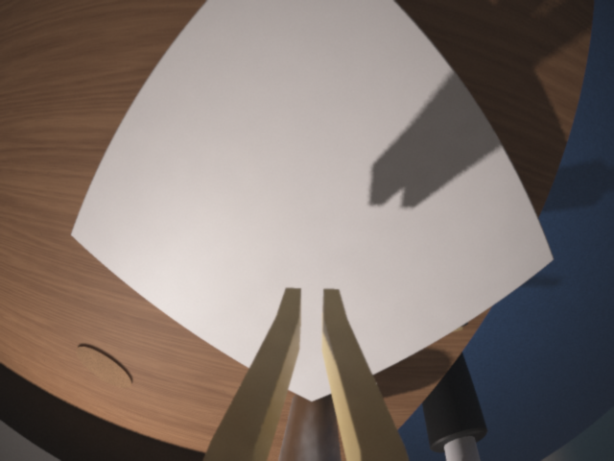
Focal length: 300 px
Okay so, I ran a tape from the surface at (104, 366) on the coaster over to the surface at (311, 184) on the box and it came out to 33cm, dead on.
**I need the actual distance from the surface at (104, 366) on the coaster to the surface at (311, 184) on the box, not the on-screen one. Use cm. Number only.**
33

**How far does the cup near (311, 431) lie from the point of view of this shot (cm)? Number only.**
21.4

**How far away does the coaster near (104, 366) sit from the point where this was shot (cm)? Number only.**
27

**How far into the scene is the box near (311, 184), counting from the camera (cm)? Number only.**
11.5

